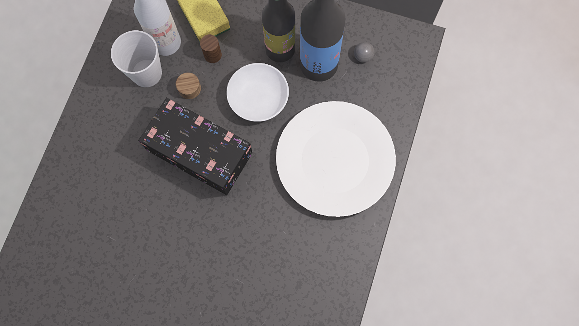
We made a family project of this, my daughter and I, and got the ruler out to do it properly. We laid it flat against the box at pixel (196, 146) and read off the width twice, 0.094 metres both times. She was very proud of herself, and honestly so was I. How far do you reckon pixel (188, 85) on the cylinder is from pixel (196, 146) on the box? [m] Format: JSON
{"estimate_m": 0.13}
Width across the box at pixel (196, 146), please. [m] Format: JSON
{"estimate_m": 0.094}
